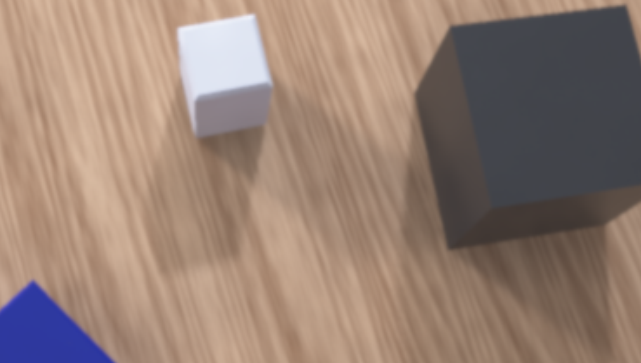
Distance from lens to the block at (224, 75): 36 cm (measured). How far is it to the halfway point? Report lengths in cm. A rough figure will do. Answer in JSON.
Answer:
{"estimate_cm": 18}
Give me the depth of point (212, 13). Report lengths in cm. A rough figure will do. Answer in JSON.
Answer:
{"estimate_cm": 41}
